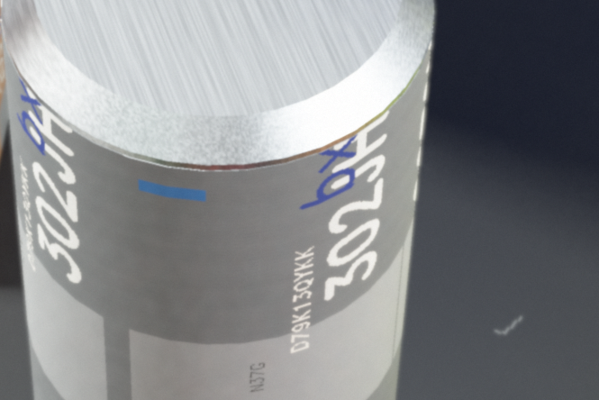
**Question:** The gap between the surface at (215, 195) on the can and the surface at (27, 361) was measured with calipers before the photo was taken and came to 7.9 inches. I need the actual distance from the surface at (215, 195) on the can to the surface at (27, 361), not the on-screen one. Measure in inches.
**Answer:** 7.9

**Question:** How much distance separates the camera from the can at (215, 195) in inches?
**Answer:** 16.6

